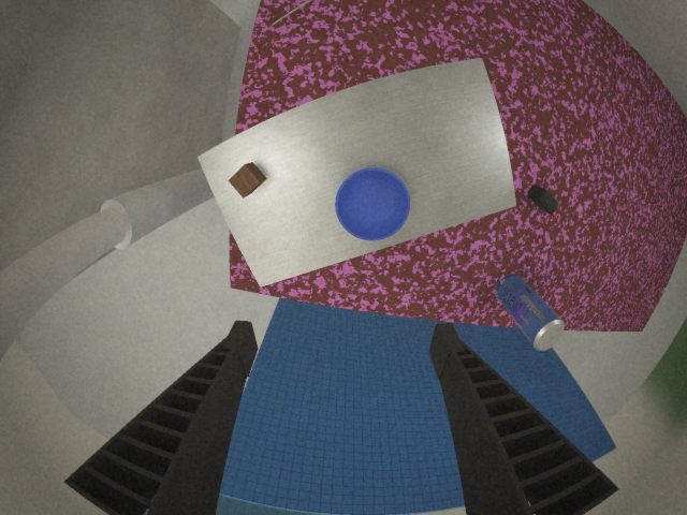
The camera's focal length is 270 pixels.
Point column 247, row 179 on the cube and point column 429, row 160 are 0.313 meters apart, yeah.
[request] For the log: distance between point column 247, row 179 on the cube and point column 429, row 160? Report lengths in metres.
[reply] 0.313 meters
